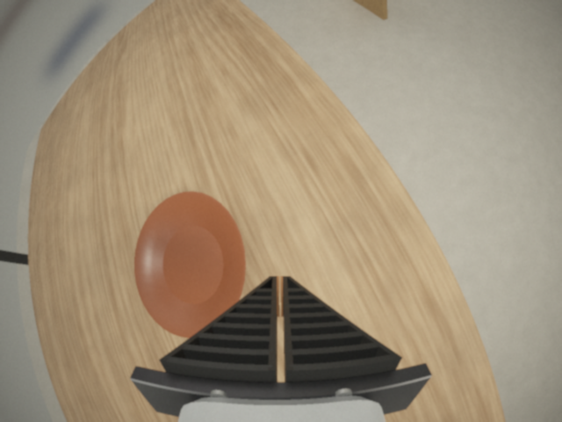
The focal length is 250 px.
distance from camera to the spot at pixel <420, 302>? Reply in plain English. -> Somewhere near 166 mm.
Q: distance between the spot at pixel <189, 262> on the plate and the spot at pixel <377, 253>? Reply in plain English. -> Looks like 175 mm.
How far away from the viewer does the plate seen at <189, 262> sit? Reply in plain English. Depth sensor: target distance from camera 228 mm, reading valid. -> That's given as 228 mm.
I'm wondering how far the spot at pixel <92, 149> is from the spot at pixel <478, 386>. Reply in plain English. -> Straight line: 610 mm.
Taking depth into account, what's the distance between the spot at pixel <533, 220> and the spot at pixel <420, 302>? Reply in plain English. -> 1154 mm
